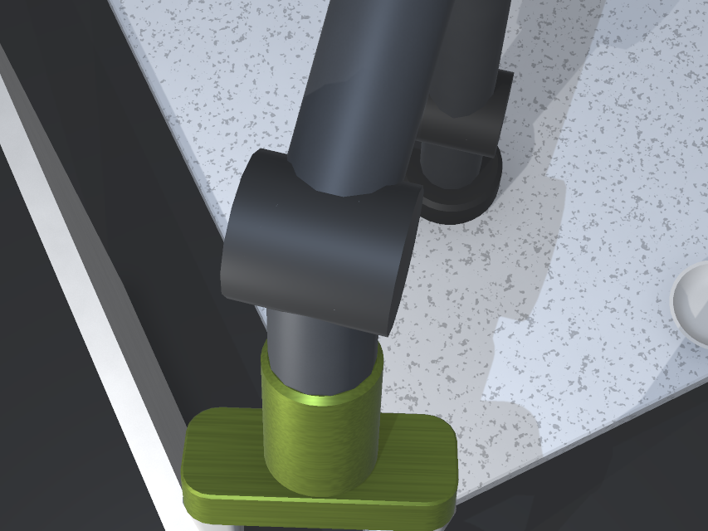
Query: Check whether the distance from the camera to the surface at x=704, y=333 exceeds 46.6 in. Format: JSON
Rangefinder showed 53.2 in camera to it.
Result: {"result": true}
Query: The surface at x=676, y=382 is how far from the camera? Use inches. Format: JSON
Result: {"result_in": 52.7}
